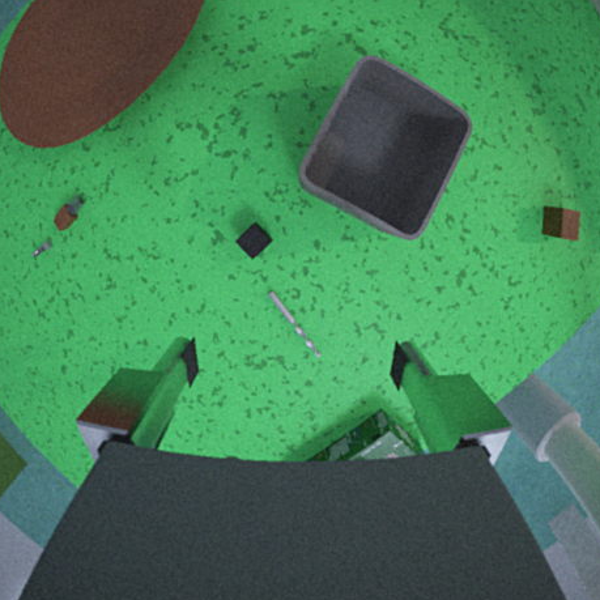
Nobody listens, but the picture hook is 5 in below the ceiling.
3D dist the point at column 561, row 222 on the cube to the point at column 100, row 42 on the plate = 18 in
